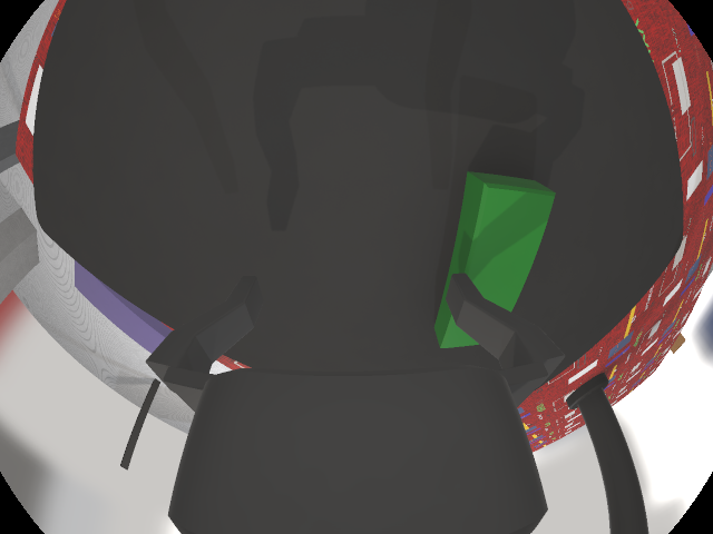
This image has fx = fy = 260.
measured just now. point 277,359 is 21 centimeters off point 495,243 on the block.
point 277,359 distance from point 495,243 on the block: 21 centimeters
